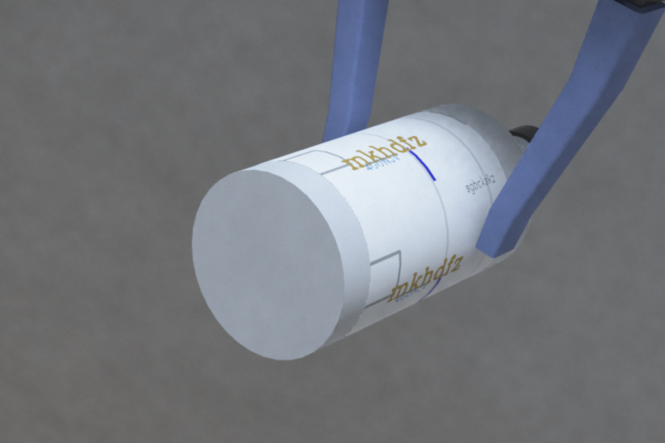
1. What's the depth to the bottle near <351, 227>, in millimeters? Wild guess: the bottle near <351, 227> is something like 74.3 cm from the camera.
559 millimeters or so.
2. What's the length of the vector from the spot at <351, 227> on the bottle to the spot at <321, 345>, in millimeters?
About 43 millimeters, straight-line.
